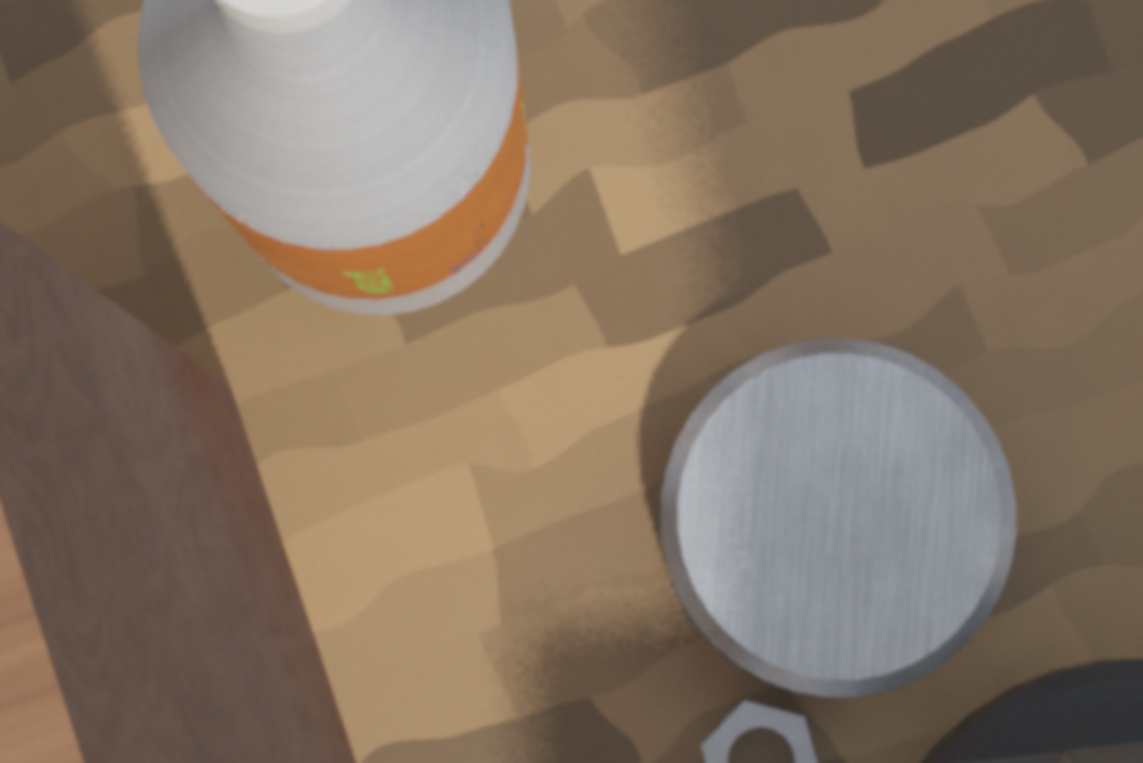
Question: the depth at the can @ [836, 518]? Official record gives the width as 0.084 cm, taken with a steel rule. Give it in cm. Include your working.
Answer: 0.084 cm can't be right, so I'll go by the picture.
Actual size ≈ 8.4 cm
Endpoints: (668, 461), (1007, 574)
Apparent size = sqrt((1007 - 668)^2 + (574 - 461)^2) = 357 px
Focal length ≈ 3610 px
Depth = focal length * actual size / apparent size = 3610 * 8.4 / 357 = 84.9 cm
